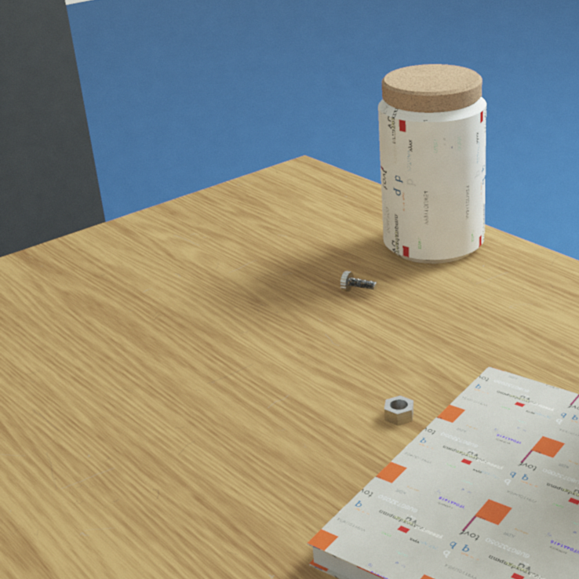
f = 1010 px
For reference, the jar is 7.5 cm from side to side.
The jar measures 7.5 cm across.
